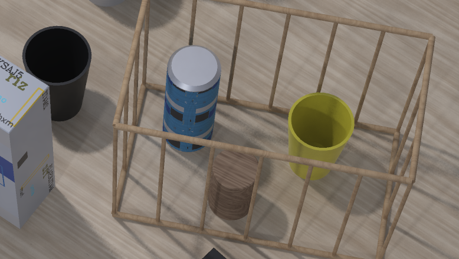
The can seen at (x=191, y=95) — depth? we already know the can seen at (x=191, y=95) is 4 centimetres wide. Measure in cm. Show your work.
Real size ≈ 4.0 cm (your figure)
Endpoints: (166, 87), (217, 94)
Size in pixels = √((217 - 166)² + (94 - 87)²) = 51 px
Focal length ≈ 1520 px
Depth = focal length × real size / size in pixels = 1520 × 4.0 / 51 = 119.2 cm
